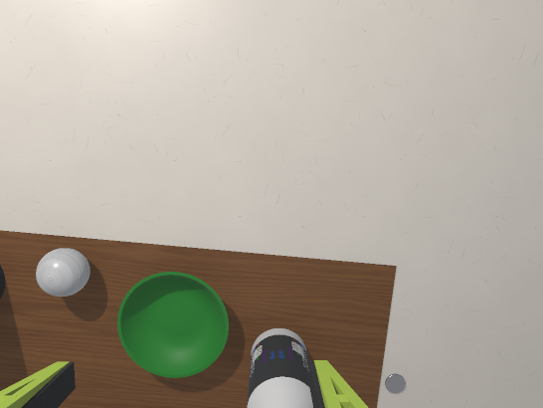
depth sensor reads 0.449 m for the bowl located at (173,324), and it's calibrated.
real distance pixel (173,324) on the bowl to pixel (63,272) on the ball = 0.134 m
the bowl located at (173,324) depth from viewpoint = 0.449 m
